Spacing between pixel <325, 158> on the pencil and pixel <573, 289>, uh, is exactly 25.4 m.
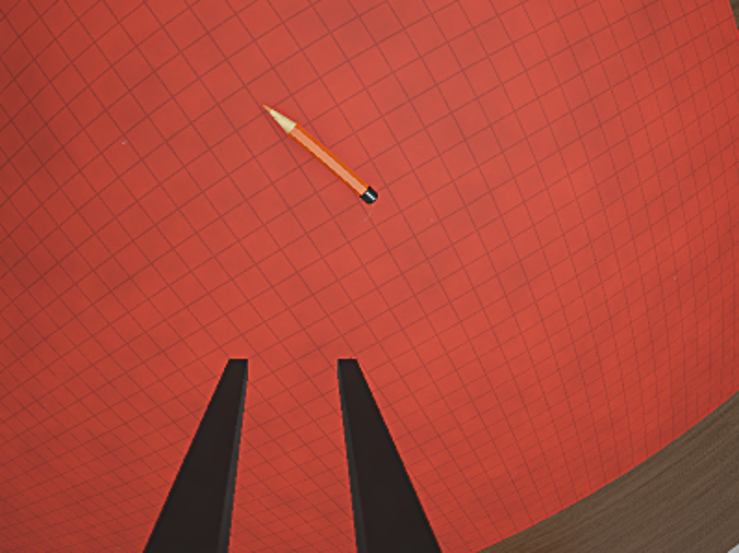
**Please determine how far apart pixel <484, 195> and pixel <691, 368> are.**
~38.7 cm

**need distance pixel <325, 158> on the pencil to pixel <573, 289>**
25.4 m can't be right. It looks like about 25.4 cm.

